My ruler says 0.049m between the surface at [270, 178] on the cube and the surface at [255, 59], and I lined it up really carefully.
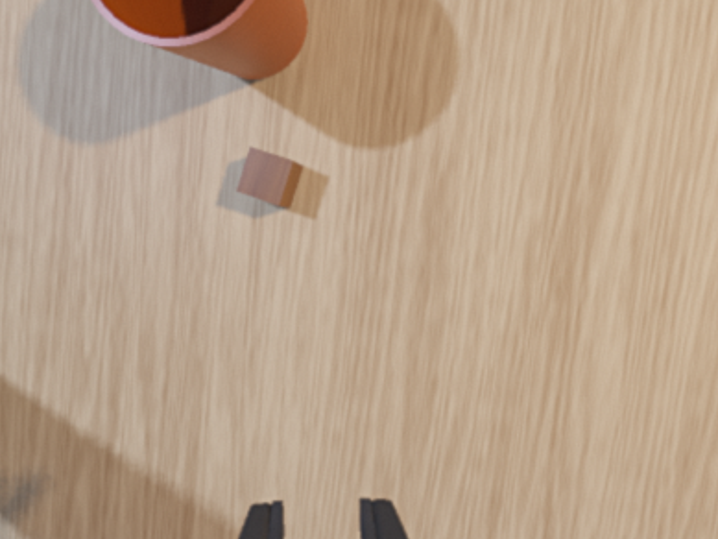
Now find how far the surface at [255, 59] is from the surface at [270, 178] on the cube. 0.049m.
